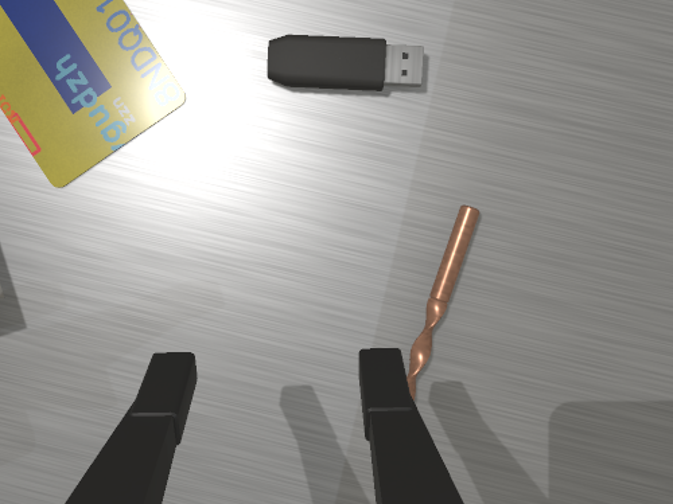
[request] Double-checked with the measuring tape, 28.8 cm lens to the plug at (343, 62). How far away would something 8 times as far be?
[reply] 230.4 cm
